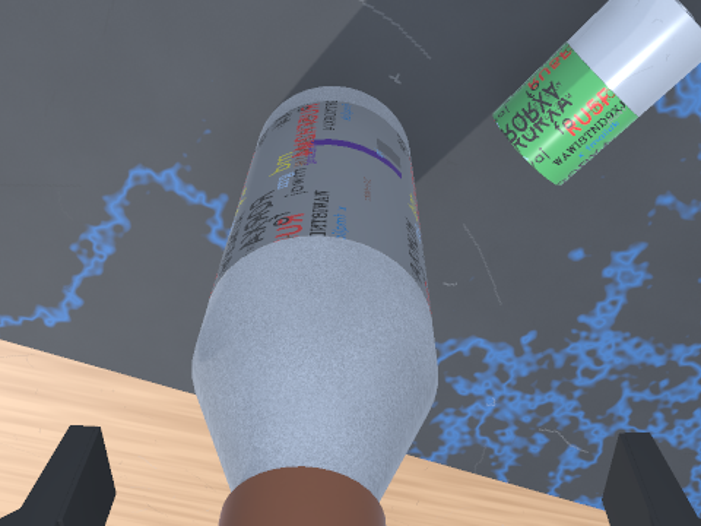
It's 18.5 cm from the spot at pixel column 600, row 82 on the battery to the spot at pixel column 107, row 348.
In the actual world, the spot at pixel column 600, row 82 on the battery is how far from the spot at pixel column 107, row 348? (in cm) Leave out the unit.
18.5

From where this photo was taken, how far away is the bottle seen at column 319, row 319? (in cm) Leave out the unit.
12.8

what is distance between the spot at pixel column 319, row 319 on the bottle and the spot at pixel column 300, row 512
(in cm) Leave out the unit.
3.5

